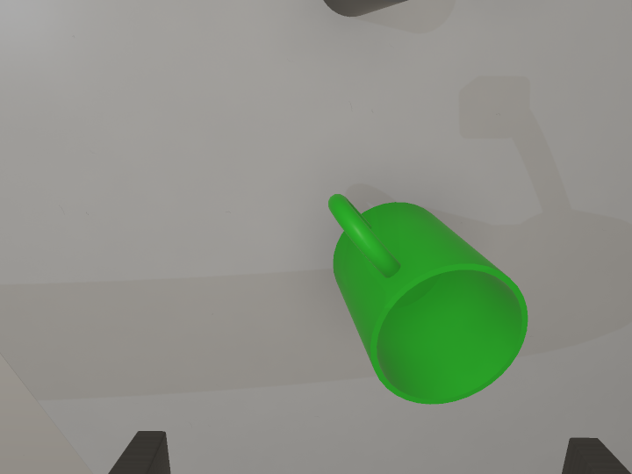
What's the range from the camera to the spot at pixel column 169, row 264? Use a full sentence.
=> Measured from the camera, the spot at pixel column 169, row 264 is 0.274 m away.
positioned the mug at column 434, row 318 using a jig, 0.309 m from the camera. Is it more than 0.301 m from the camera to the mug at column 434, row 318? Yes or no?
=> yes
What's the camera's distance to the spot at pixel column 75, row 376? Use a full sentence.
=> The spot at pixel column 75, row 376 sits 0.318 m from the camera.
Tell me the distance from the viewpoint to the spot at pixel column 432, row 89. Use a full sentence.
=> The camera is separated from the spot at pixel column 432, row 89 by 0.282 m.
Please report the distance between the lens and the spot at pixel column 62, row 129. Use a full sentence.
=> The spot at pixel column 62, row 129 is at a depth of 0.258 m.
